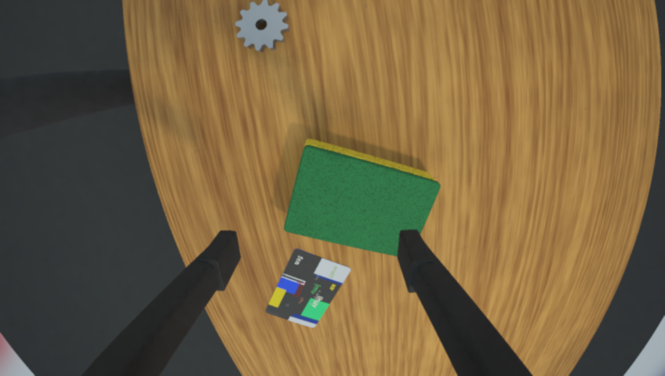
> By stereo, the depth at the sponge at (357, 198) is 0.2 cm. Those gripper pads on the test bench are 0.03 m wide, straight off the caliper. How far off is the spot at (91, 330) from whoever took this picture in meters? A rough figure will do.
1.39 m
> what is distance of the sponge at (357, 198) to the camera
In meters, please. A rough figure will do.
It looks closer to 0.2 m, so I'd double-check that 0.2 cm.
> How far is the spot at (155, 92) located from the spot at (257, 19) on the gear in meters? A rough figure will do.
0.1 m
